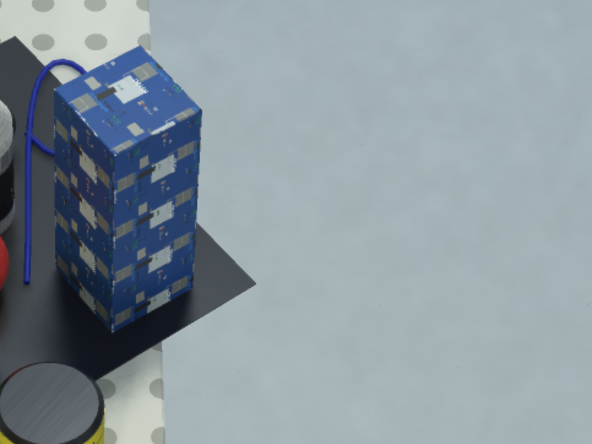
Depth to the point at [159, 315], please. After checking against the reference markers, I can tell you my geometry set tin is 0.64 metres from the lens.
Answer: That's 2.04 metres.
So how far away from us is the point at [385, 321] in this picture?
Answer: Somewhere near 3.08 metres.
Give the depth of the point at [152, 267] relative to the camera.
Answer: About 2 metres.
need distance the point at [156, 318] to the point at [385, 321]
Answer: That's roughly 1.06 metres.
